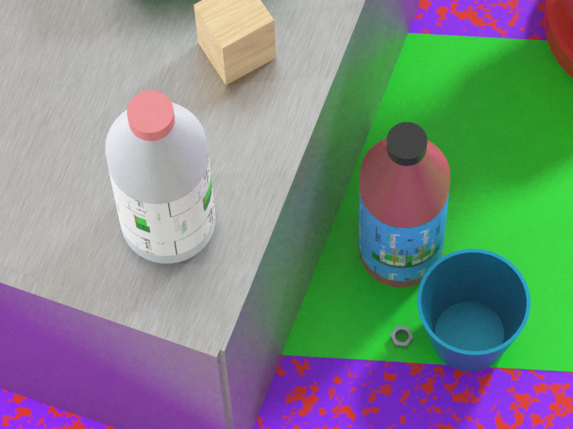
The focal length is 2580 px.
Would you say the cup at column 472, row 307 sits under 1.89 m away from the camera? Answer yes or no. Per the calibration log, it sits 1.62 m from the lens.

Yes.

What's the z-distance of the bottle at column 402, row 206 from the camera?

1.52 m.

